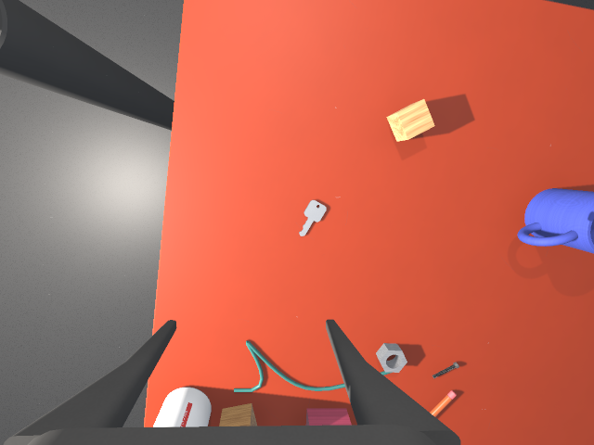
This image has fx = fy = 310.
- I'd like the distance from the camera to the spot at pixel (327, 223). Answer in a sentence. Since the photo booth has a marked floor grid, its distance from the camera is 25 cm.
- Along the camera's viewing axis, the spot at pixel (327, 223) is 25 cm out.
